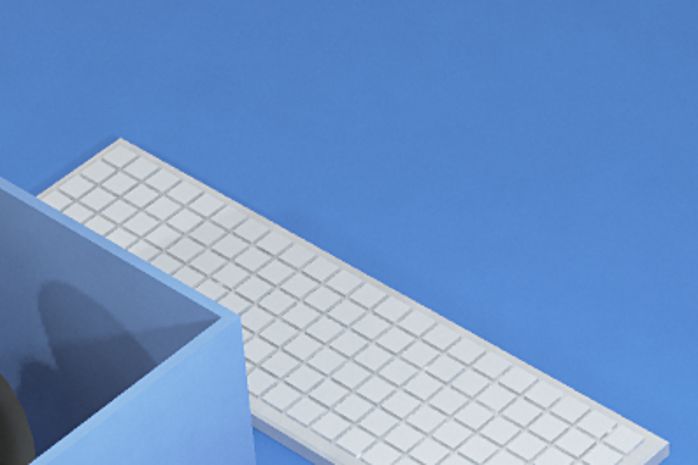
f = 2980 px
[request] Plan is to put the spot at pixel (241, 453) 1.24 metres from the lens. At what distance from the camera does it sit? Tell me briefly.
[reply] The depth at the spot at pixel (241, 453) is 1.49 metres.
